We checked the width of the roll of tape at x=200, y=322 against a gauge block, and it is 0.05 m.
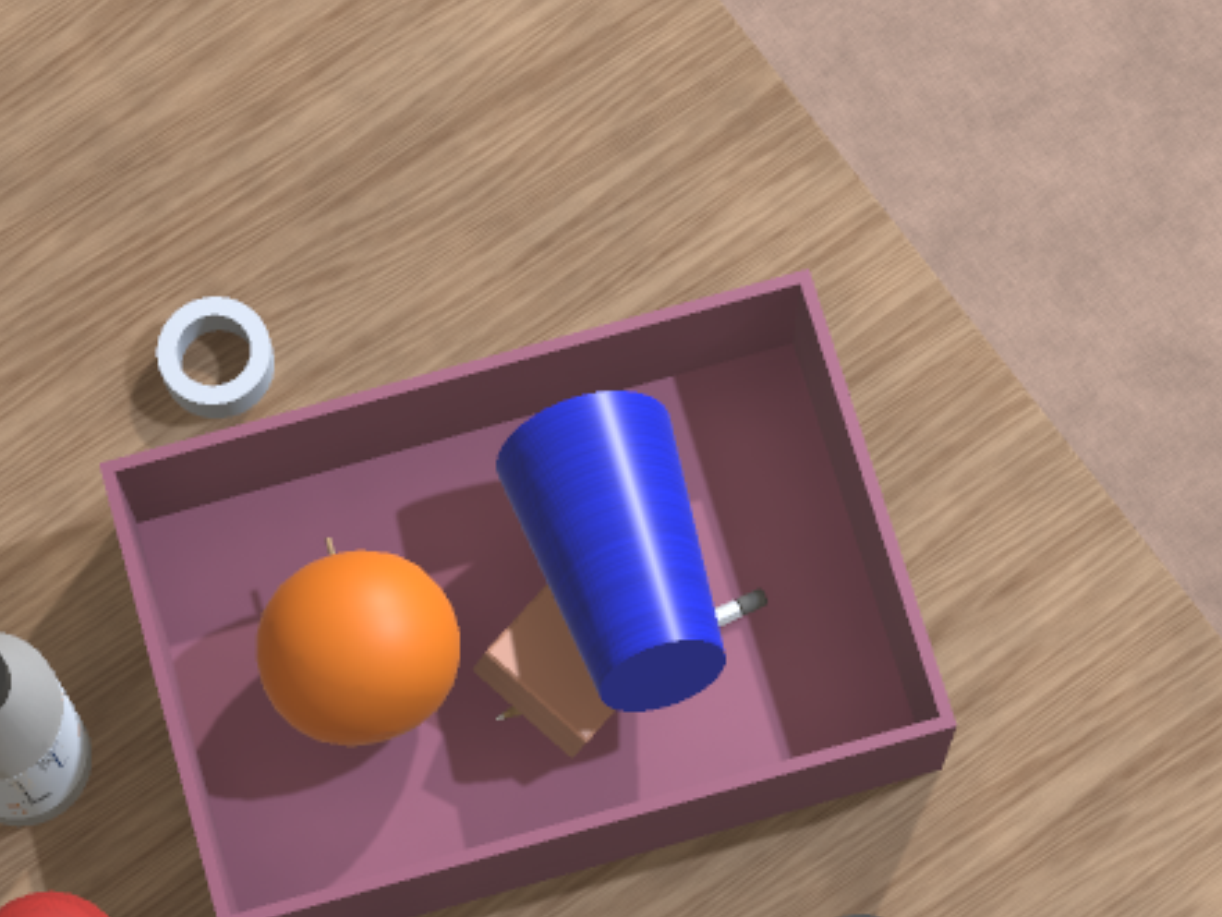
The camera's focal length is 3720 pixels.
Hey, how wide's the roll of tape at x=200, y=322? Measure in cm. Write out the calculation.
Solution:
Physical size: about 5.0 cm (your figure)
Answer: 5.0 cm
